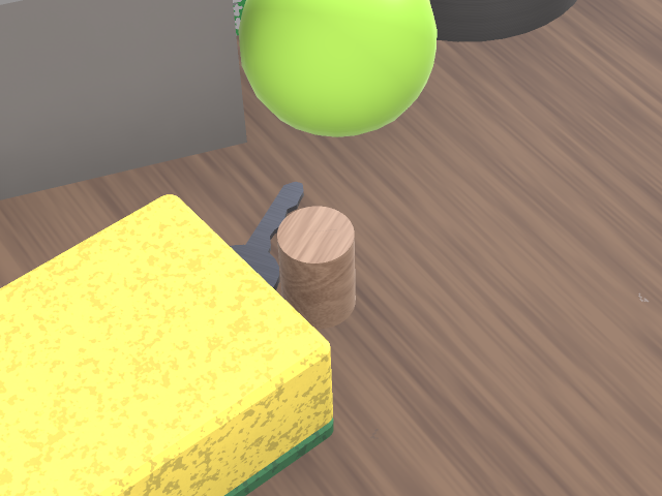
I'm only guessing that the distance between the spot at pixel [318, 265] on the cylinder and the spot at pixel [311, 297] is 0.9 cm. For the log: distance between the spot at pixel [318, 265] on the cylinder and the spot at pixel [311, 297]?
Looks like 1.4 cm.
